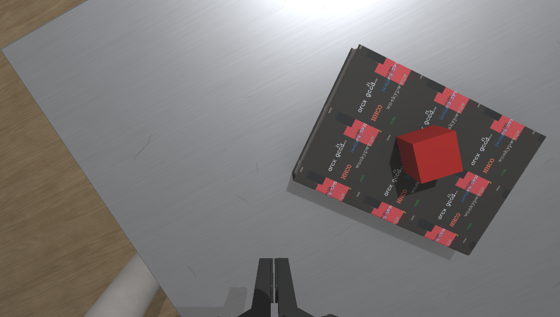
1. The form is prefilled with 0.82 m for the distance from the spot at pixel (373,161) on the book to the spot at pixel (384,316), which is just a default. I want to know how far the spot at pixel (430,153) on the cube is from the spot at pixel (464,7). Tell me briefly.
Roughly 0.146 m.
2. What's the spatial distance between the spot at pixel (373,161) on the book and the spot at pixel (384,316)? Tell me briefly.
Roughly 0.197 m in a straight line.
